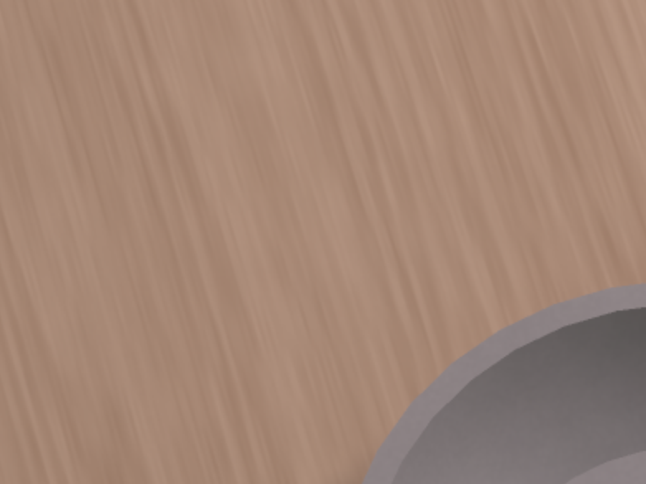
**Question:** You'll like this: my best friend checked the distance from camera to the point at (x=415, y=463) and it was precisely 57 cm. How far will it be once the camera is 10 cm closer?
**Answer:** Going by the figure you gave, it's 47 cm.

